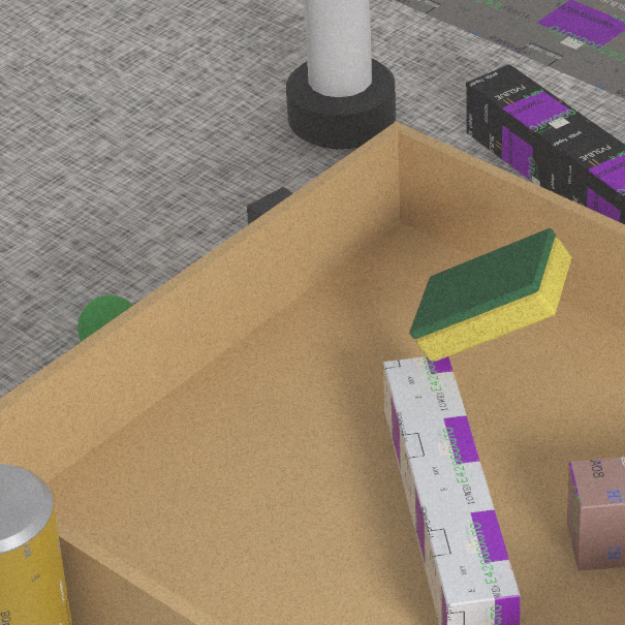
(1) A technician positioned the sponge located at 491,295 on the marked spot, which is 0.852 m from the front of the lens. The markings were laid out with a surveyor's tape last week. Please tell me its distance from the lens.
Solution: It's 0.852 m away.
